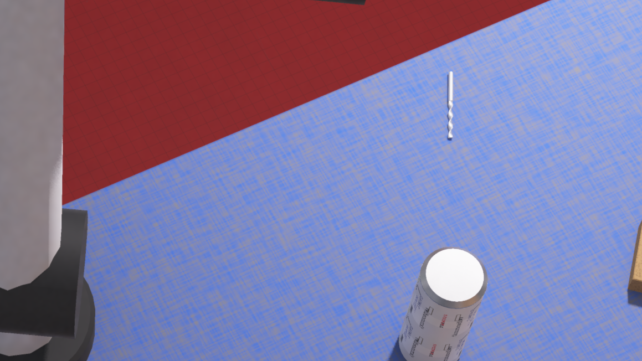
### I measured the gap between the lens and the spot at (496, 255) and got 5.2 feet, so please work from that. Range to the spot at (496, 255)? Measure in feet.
5.2 feet

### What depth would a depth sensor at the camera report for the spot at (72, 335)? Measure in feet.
About 4.7 feet

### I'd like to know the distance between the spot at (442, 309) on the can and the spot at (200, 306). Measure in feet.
About 0.6 feet

